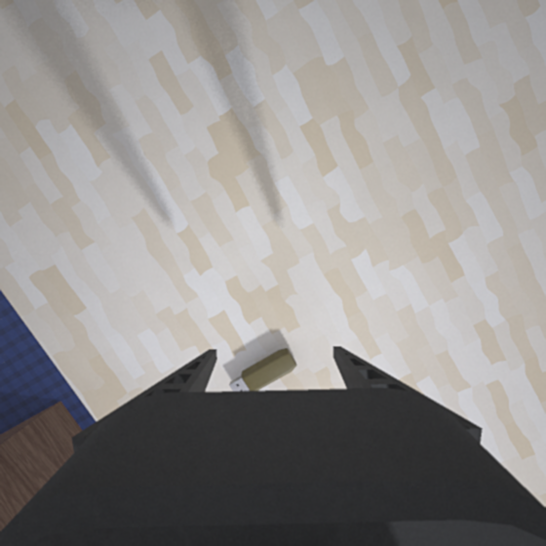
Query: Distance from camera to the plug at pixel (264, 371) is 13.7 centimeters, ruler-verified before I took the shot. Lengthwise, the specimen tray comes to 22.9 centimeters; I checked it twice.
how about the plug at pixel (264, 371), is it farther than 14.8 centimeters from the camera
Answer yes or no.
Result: no
